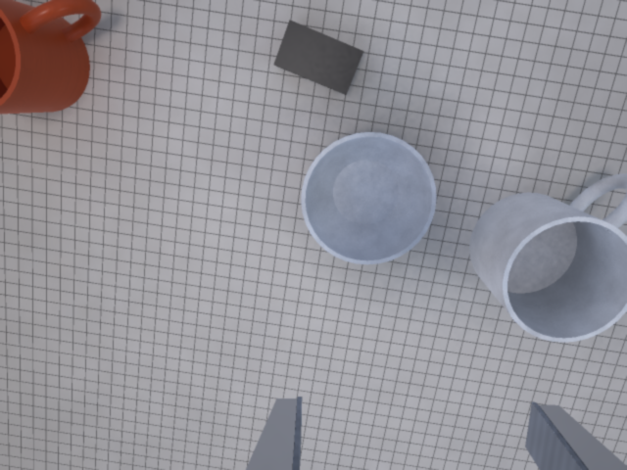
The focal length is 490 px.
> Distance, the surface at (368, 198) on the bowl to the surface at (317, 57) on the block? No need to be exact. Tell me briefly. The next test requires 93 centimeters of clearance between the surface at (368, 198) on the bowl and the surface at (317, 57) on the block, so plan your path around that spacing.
About 11 centimeters apart.
